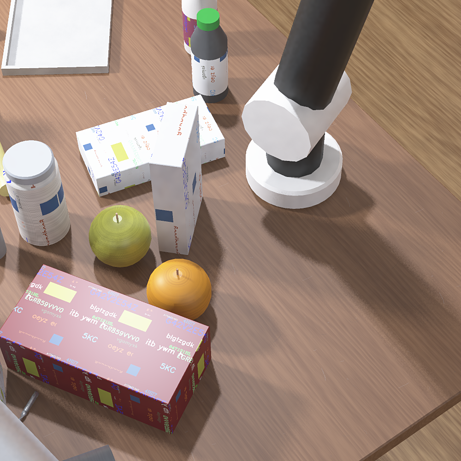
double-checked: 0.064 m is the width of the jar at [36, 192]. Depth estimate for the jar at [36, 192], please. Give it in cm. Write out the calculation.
Real size ≈ 6.4 cm (as stated)
Edges: (10, 200), (62, 185)
Apparent size = √((62 − 10)² + (200 − 185)²) = 54 px
Focal length ≈ 1060 px
Depth = focal length × real size ÷ apparent size = 1060 × 6.4 ÷ 54 = 125.6 cm
